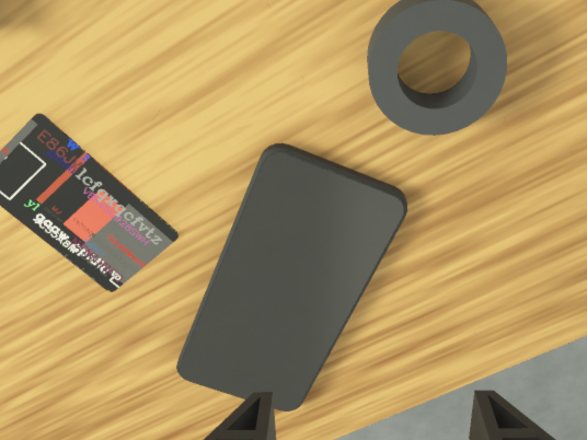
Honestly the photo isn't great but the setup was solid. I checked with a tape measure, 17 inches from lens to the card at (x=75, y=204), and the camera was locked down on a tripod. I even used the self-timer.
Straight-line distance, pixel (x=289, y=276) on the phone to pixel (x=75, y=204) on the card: 5.4 inches.
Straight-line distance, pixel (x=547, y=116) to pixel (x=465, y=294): 5 inches.
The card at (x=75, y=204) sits 17 inches from the camera.
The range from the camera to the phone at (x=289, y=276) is 17.2 inches.
